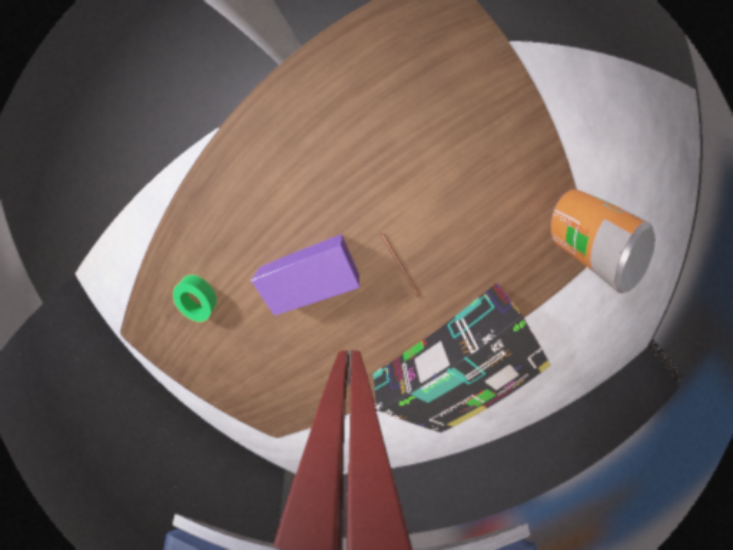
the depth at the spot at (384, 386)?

29.3 cm

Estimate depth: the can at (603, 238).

14.6 cm

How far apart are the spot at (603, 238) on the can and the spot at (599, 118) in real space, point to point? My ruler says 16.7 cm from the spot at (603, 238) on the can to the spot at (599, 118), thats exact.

16.7 cm

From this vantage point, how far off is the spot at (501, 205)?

21.4 cm

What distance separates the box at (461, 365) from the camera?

23.7 cm

